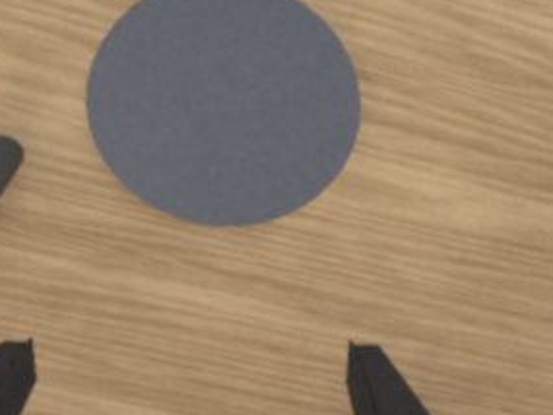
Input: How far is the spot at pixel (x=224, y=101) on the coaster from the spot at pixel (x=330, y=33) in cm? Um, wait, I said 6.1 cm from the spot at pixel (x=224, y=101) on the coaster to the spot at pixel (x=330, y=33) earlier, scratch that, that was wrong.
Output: roughly 4.7 cm
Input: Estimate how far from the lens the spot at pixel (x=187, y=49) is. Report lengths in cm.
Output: The camera is 23.3 cm from the spot at pixel (x=187, y=49).
